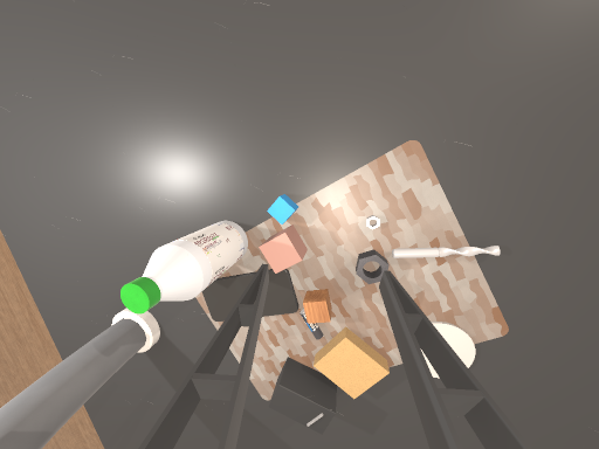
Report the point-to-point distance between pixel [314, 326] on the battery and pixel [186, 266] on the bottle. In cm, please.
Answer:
I get 21.6 cm.
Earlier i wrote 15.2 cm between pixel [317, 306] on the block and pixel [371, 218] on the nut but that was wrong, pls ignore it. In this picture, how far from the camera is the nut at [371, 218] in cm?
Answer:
It's about 29.7 cm away.
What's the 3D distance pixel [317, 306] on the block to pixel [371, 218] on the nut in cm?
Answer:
They're about 14.4 cm apart.
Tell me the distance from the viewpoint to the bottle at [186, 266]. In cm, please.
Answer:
23.1 cm or so.
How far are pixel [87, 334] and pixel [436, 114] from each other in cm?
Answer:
About 74.8 cm.
